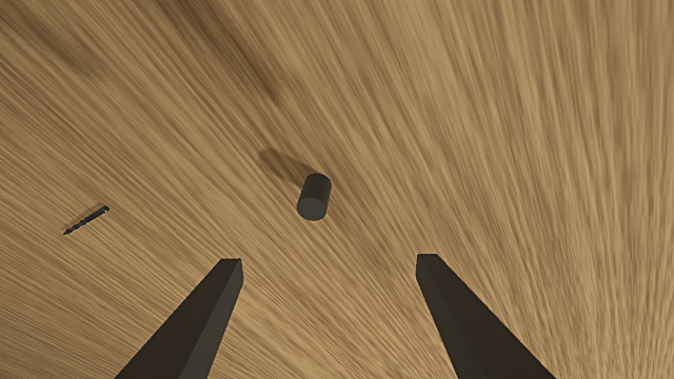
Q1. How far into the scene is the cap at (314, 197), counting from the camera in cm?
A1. 15.8

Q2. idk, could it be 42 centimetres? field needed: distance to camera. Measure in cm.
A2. 15.8

